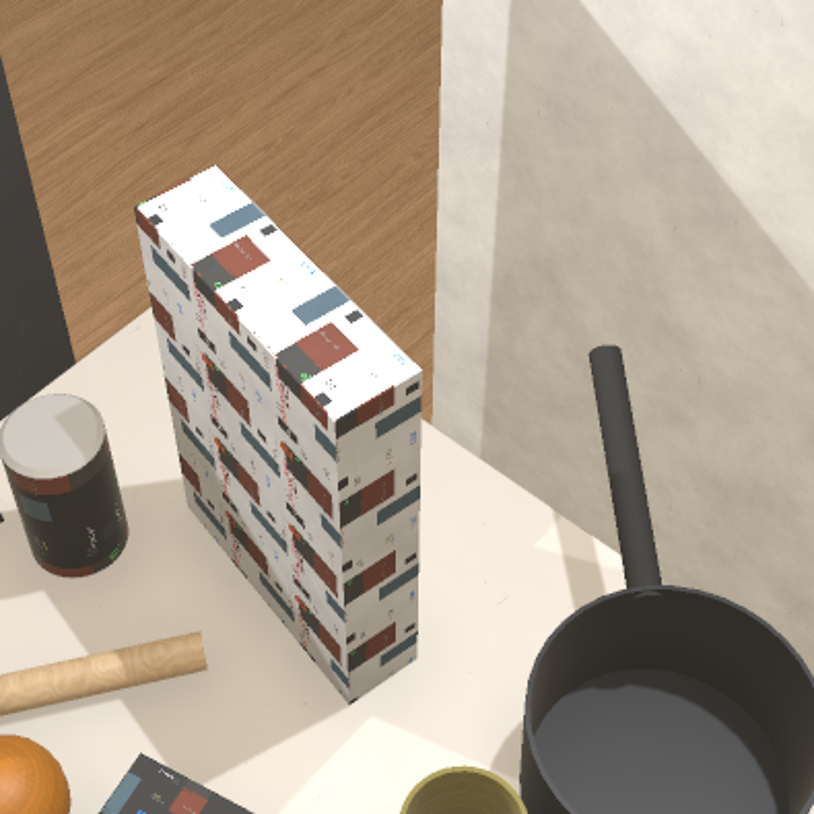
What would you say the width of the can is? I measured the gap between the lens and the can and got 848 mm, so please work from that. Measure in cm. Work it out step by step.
Depth = 84.8 cm (your figure)
Edge pixels: (14, 501), (115, 470)
Apparent size = √((115 - 14)² + (501 - 470)²) = 106 px
Focal length ≈ 1540 px
Actual size = depth · apparent size / focal length = 84.8 · 106 / 1540 = 5.8 cm
